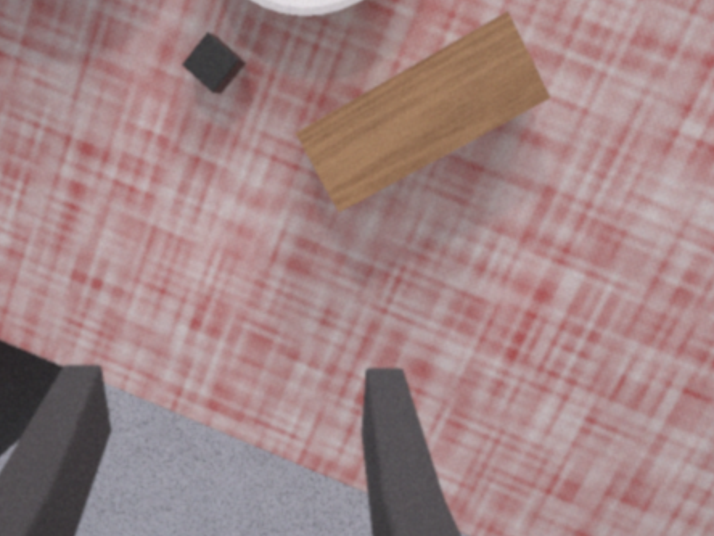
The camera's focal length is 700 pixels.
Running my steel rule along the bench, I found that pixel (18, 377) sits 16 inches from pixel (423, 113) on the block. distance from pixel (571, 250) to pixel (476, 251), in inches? 2
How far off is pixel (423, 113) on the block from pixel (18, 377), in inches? 16
